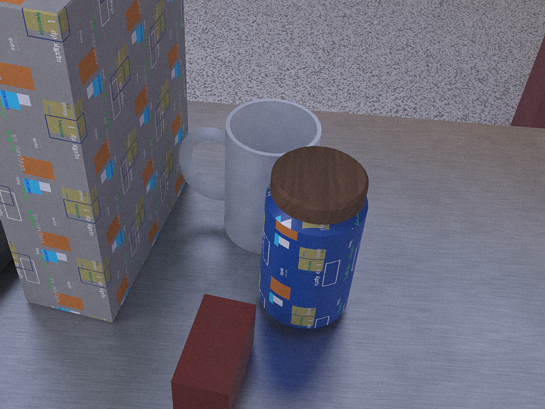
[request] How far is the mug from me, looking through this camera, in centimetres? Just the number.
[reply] 43.7
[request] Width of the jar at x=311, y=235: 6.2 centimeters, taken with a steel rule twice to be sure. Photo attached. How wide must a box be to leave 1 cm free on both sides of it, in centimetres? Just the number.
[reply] 8.2
